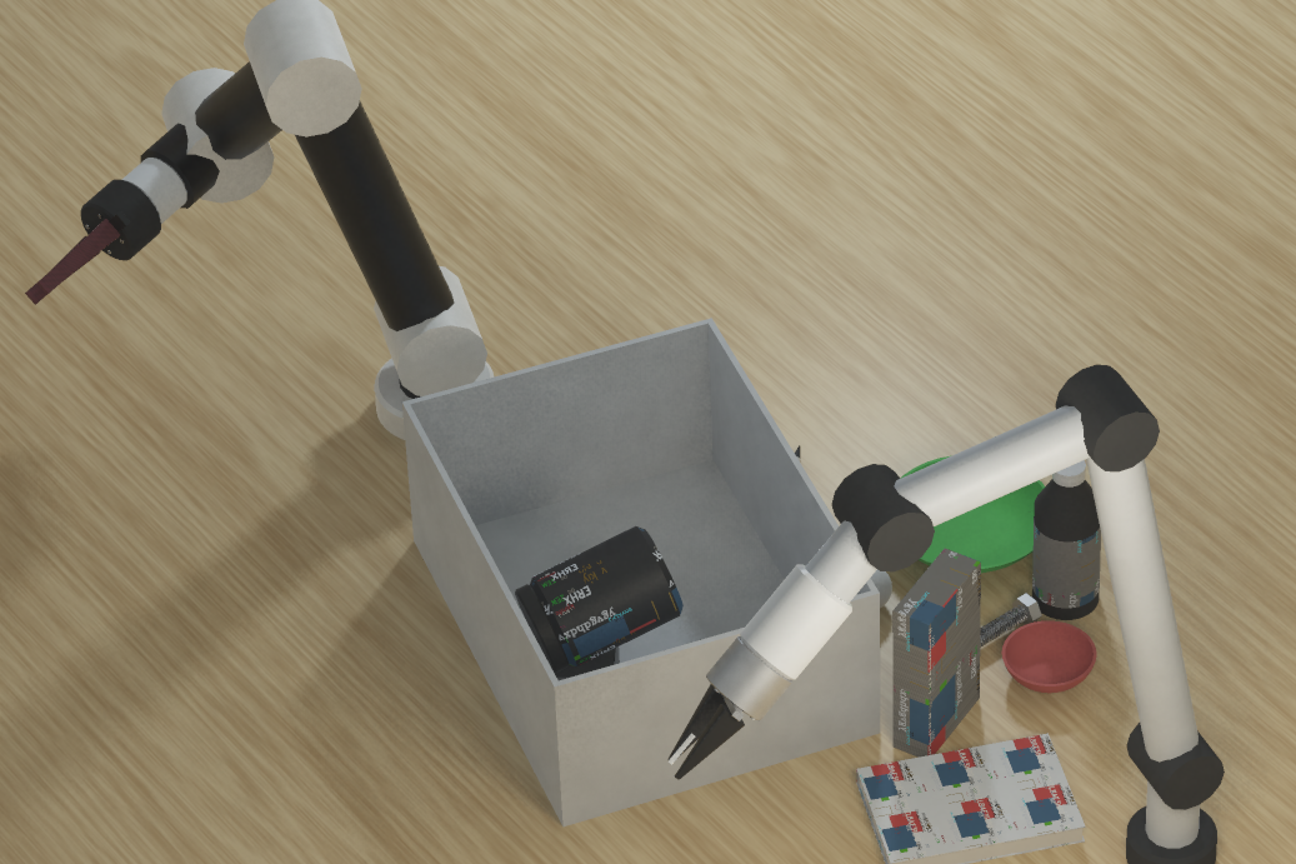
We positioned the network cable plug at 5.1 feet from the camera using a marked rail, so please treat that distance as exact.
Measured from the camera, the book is 15.4 feet away.
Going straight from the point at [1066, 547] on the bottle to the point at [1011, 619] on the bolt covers 0.3 feet.
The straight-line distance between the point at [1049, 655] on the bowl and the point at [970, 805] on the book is 0.7 feet.
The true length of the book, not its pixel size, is 0.6 feet.
